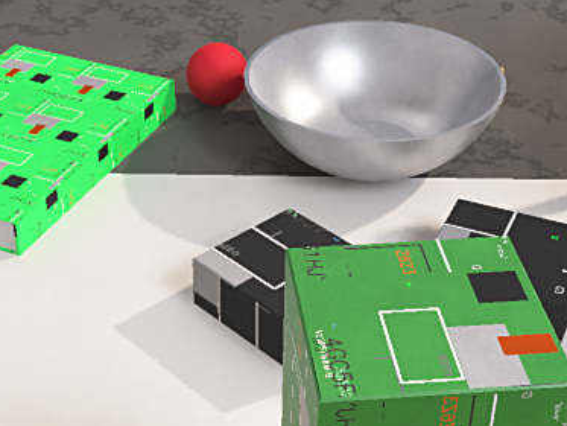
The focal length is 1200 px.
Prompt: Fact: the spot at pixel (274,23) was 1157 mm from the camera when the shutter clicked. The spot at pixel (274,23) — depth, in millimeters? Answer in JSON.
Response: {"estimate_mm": 1157}

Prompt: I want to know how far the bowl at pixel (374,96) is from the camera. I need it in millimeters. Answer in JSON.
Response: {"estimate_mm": 1007}

